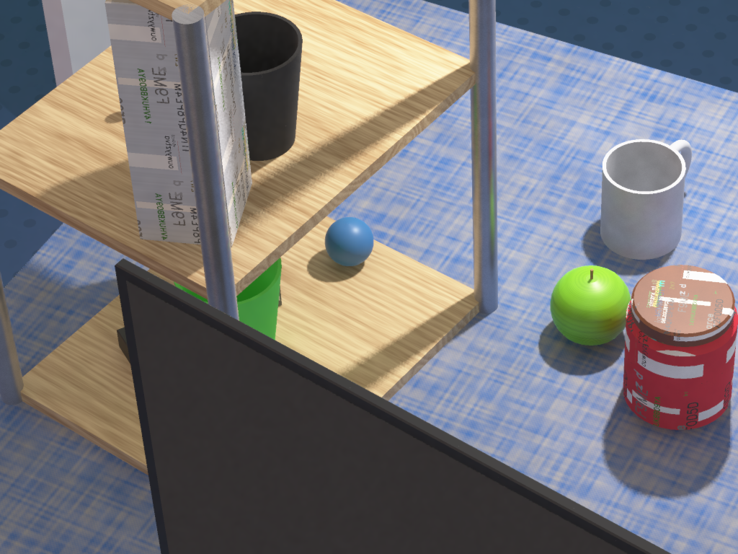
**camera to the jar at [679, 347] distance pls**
approximately 1.89 m

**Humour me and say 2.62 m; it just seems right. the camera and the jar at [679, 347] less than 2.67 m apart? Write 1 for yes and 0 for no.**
1

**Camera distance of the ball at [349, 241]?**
approximately 2.06 m

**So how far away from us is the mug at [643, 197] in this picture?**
approximately 2.05 m

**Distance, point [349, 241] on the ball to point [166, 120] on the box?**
approximately 0.42 m

